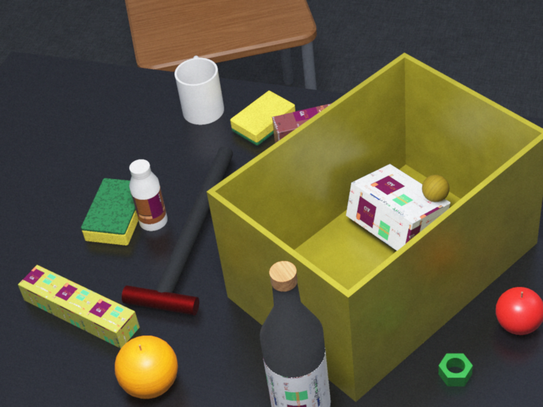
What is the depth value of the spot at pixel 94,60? 3.34m
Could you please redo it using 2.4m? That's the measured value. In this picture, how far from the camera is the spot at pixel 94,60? 2.4m
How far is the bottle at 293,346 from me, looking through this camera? 0.9m
